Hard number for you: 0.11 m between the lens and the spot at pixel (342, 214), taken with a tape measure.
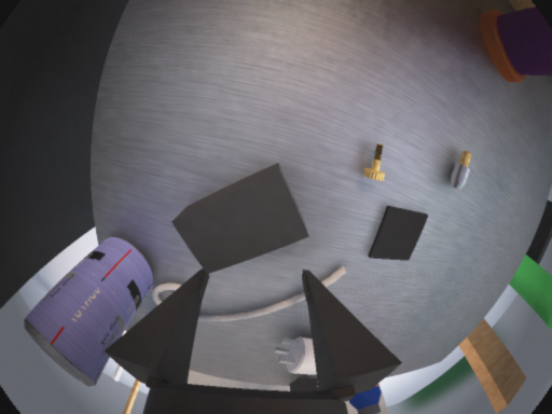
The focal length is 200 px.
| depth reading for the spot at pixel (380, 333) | 0.16 m |
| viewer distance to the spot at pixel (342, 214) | 0.11 m |
